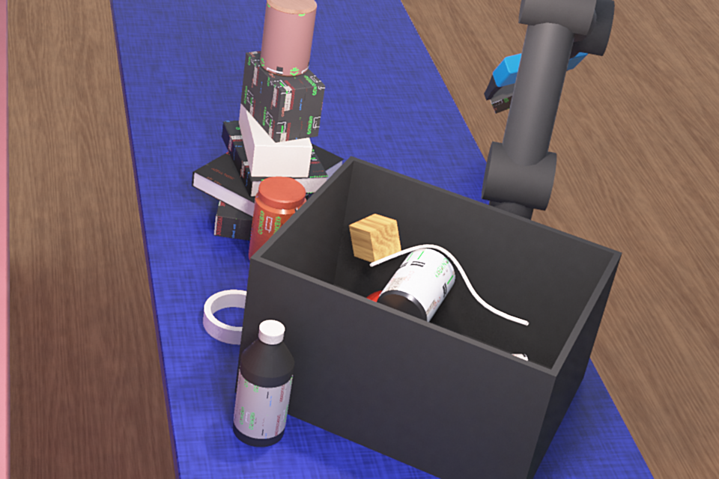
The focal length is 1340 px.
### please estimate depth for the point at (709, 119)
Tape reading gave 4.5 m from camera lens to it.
4.5 m.

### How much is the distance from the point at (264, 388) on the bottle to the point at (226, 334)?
About 0.22 m.

